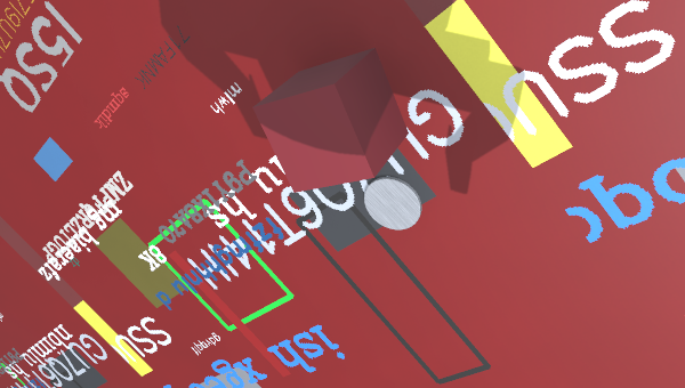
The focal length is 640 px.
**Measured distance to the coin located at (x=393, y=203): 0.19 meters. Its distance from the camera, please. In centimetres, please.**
19

